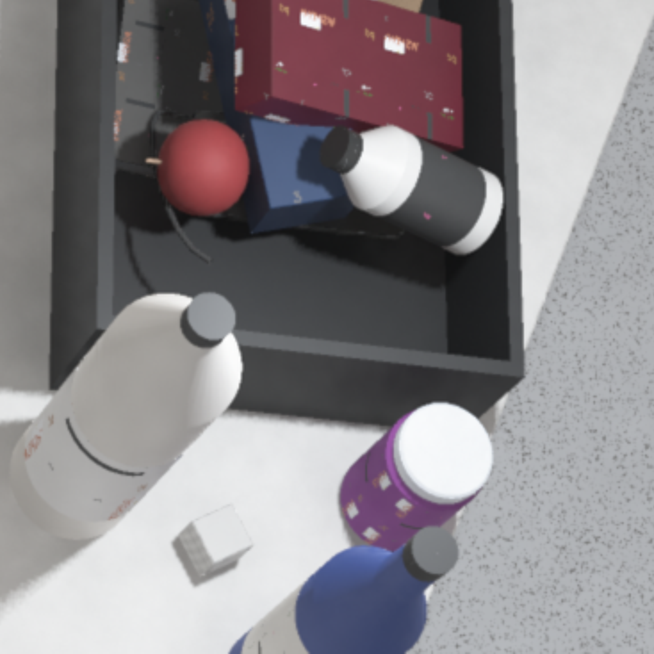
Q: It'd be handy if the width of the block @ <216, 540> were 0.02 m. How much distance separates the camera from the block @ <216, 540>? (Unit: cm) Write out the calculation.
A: Real span ≈ 4.3 cm
Edges: (187, 554), (243, 526)
Span in pixels = √((243 − 187)² + (554 − 526)²) = 63 px
Focal length ≈ 3570 px
Depth = focal length × real span ÷ span in pixels = 3570 × 4.3 ÷ 63 = 243.7 cm
